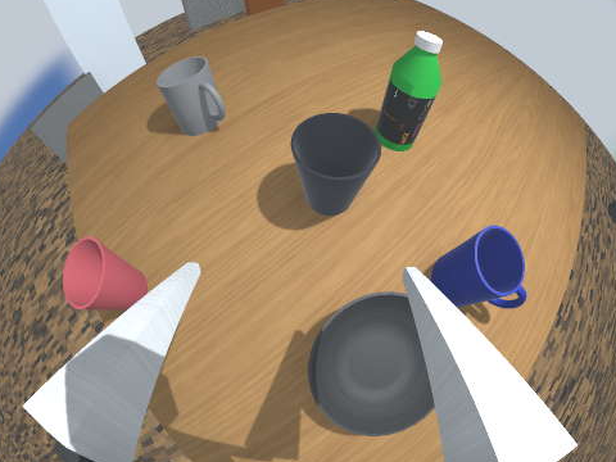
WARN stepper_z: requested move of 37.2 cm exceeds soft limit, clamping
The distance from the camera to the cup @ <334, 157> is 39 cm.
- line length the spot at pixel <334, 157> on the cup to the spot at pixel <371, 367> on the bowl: 33.1 cm
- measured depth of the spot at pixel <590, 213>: 158.3 cm
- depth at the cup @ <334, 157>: 39 cm
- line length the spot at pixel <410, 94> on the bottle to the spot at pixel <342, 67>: 34.7 cm
